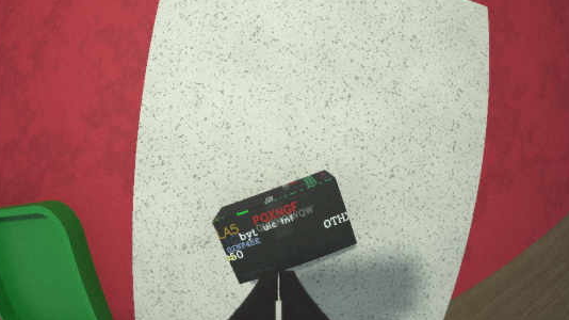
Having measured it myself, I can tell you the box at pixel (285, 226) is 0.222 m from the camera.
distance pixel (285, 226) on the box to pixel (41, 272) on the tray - 0.29 m
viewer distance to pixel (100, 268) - 0.268 m
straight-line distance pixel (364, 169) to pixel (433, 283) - 0.147 m
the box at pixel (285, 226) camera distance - 0.222 m
